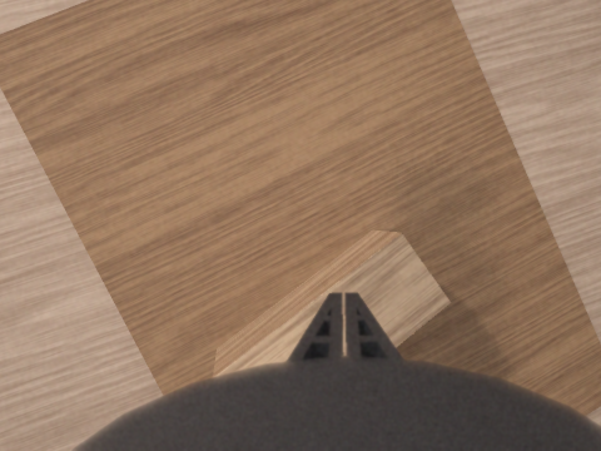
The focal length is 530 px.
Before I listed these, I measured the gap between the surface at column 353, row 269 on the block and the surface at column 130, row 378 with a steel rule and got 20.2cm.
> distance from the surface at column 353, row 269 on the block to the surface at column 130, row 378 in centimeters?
Straight line: 20.2cm.
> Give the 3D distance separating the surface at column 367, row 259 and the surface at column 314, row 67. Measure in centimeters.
It comes to 17.5cm.
